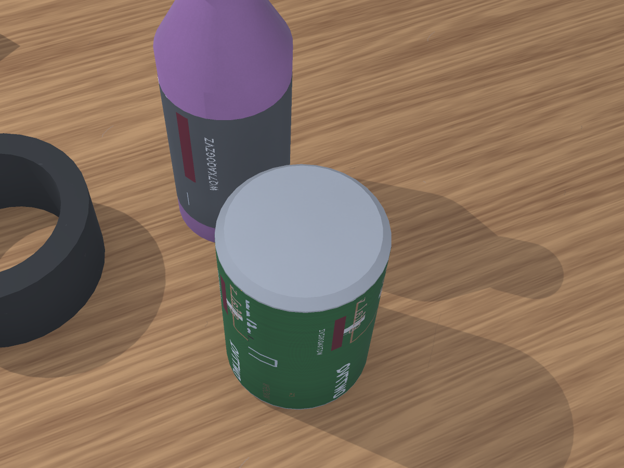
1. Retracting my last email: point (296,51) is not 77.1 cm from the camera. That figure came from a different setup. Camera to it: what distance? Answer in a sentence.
Relative to the camera, point (296,51) sits at a depth of 55.3 cm.
